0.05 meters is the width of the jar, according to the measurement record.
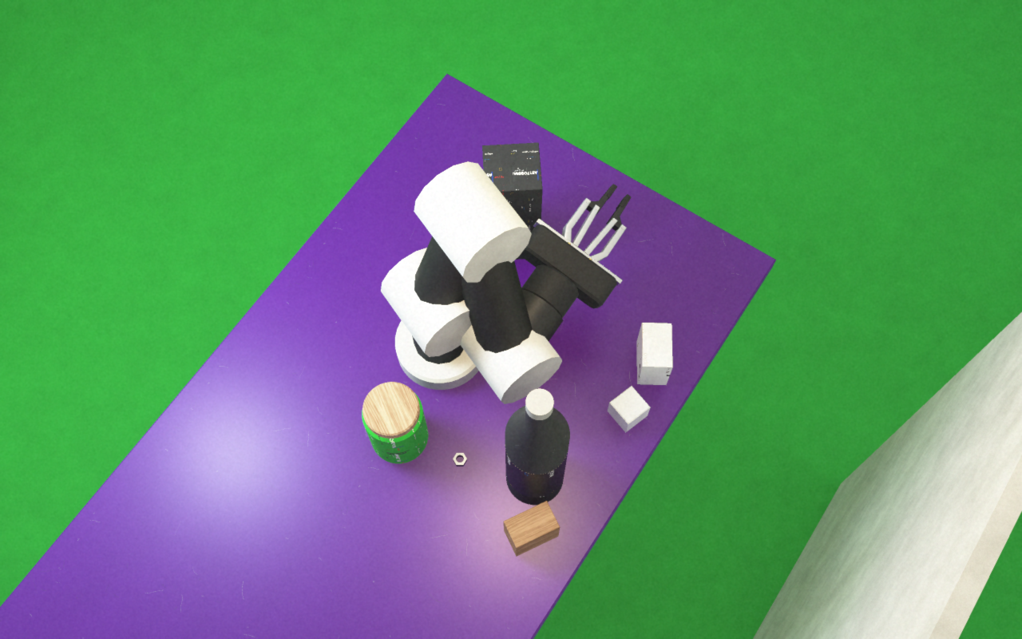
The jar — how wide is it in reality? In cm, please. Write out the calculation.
Physical size = 5.0 cm (from the question)
So the width is 5.0 cm.
